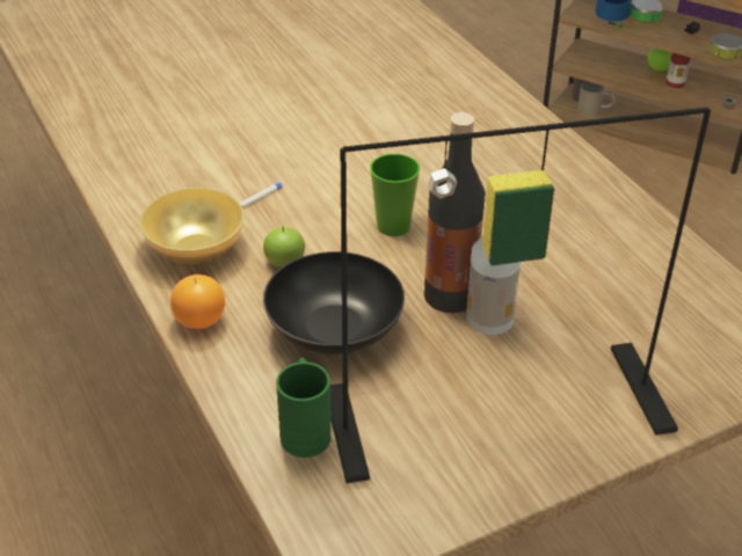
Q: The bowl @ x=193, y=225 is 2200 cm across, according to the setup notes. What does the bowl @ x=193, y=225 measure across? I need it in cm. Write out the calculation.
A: 2200 cm can't be right, so I'll go by the picture.
Depth ≈ 170.4 cm
Edges: (140, 225), (241, 225)
Apparent size = 241 − 140 = 101 px
Focal length ≈ 1140 px
Real size = depth × apparent size / focal length = 170.4 × 101 / 1140 = 15.1 cm
